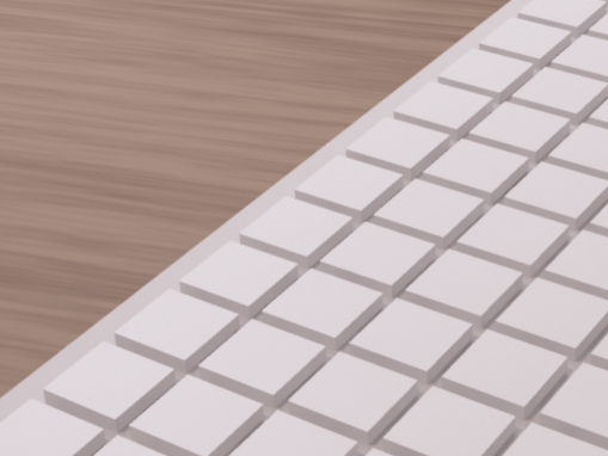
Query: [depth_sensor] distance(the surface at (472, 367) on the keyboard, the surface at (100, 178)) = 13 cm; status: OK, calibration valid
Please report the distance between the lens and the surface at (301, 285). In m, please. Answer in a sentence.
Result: Relative to the camera, the surface at (301, 285) sits at a depth of 0.322 meters.
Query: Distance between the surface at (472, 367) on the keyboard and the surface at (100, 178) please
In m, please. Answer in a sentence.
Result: The 3D distance between the surface at (472, 367) on the keyboard and the surface at (100, 178) comes to 0.13 meters.
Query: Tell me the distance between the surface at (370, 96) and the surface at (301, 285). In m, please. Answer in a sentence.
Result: Measured point to point, the surface at (370, 96) and the surface at (301, 285) are 0.114 meters apart.
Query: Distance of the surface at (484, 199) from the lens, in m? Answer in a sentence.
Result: The surface at (484, 199) is at a depth of 0.349 meters.
